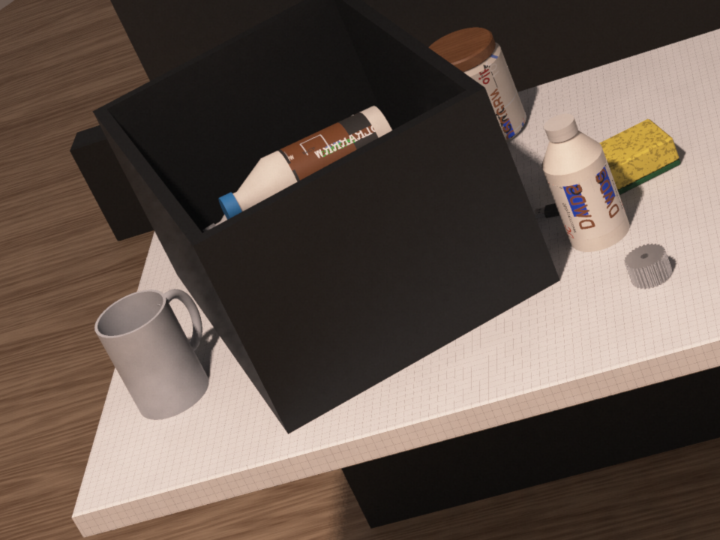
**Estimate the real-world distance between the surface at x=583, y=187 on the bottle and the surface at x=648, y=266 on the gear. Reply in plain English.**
Somewhere around 0.11m.

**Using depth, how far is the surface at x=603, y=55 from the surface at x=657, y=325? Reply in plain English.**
About 0.73m apart.

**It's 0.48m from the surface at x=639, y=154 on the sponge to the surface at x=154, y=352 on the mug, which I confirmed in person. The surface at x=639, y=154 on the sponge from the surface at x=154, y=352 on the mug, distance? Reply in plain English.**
The answer is 0.48m.

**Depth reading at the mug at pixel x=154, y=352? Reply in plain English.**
1.66m from the camera.

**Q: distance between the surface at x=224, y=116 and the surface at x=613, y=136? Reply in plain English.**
0.39m

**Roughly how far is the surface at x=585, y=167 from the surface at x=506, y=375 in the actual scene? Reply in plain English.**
It comes to 0.2m.

